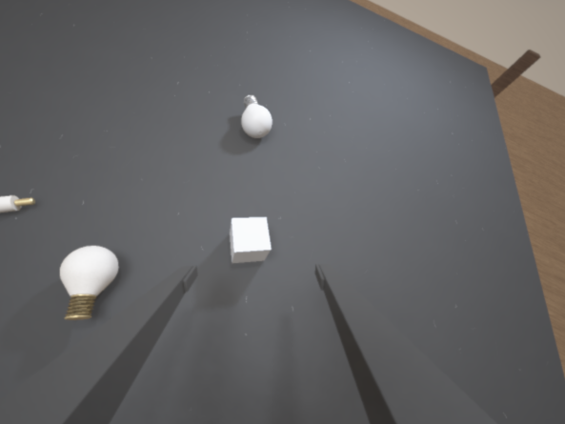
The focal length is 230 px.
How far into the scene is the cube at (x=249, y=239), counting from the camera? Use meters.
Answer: About 0.184 meters from the camera.
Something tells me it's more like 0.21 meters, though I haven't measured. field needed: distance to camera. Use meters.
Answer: Depth: 0.184 meters.
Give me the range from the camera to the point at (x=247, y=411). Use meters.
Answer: It's roughly 0.152 meters from the lens.
